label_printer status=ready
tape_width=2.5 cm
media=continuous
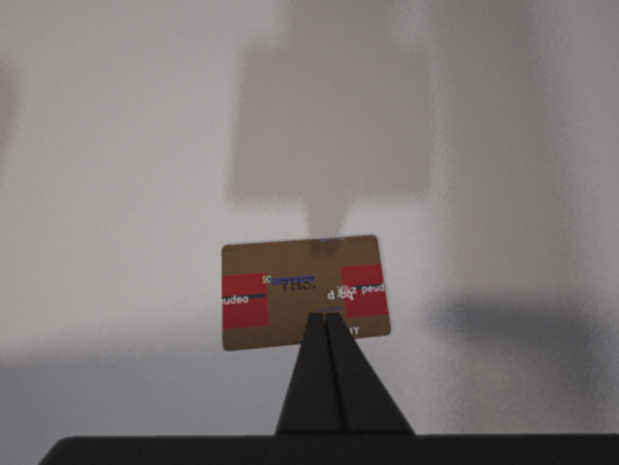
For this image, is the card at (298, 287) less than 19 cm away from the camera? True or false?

true

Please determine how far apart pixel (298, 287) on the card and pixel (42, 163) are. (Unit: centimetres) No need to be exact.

16 cm

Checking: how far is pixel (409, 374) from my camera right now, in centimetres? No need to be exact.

16 cm

